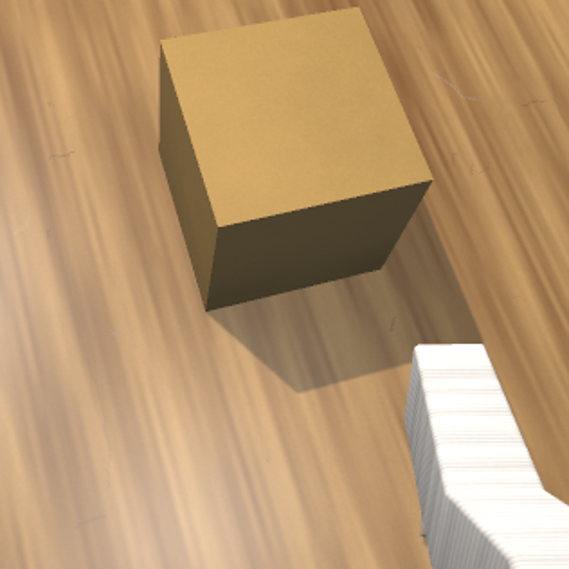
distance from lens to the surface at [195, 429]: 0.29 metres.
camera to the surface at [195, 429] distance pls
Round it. 0.29 metres
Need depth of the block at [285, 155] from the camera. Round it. 0.26 metres
